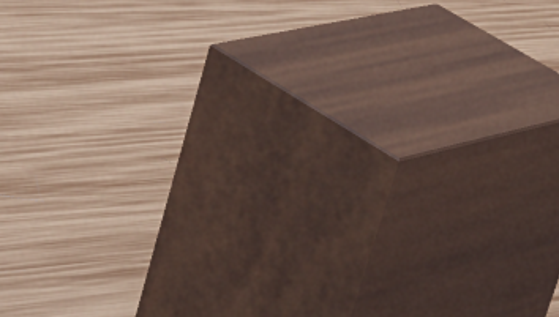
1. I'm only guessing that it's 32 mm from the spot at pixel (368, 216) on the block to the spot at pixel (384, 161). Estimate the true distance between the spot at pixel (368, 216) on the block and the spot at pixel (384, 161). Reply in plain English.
Just about 12 mm.
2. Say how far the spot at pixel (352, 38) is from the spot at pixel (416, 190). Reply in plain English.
roughly 54 mm
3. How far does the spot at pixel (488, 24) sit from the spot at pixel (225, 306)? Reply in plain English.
Looks like 268 mm.
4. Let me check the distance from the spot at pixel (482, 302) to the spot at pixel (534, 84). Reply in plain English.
Looks like 49 mm.
